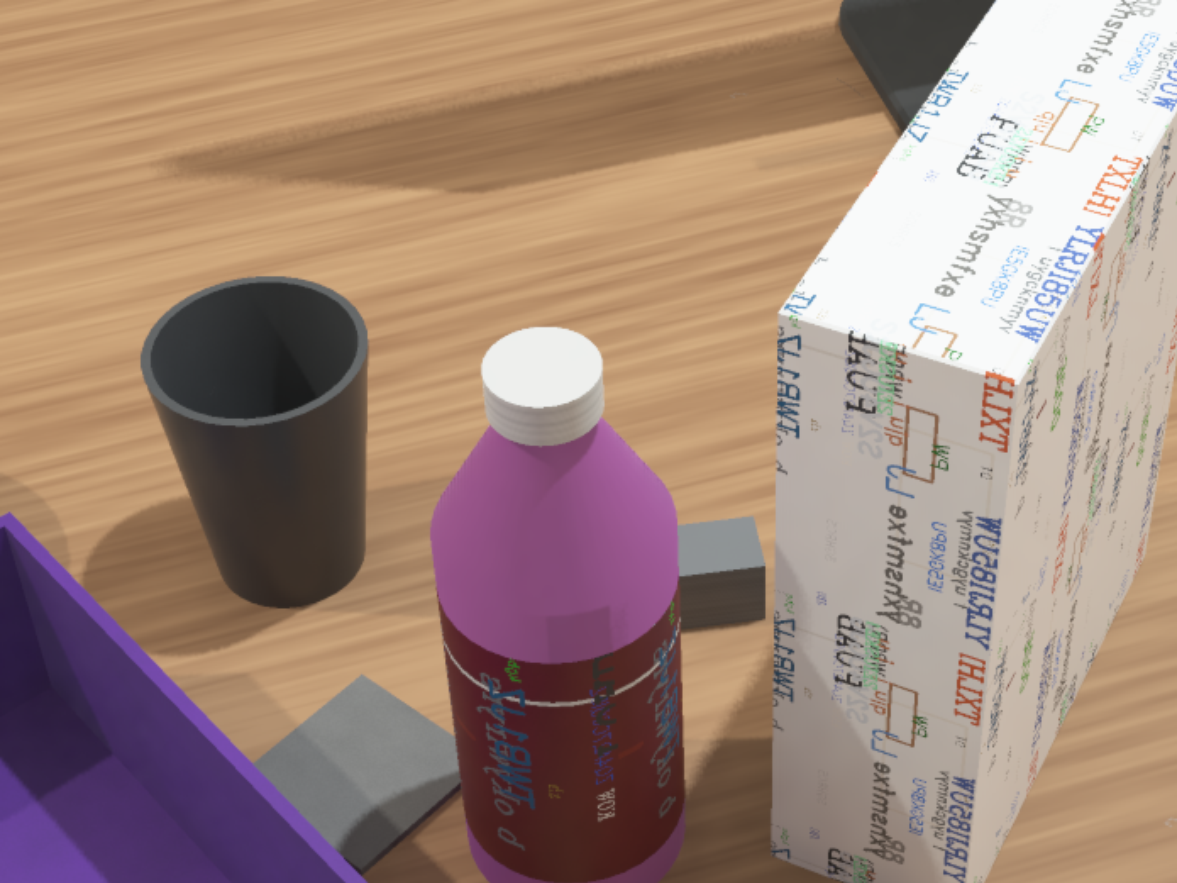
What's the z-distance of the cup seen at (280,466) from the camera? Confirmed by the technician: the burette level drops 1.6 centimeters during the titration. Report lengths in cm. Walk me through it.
Actual span ≈ 6.1 cm
Edge pixels: (168, 442), (366, 442)
Span in the image = 366 - 168 = 198 px
Focal length ≈ 2520 px
Distance from the camera = focal length × actual span / span in the image = 2520 × 6.1 / 198 = 77.6 cm
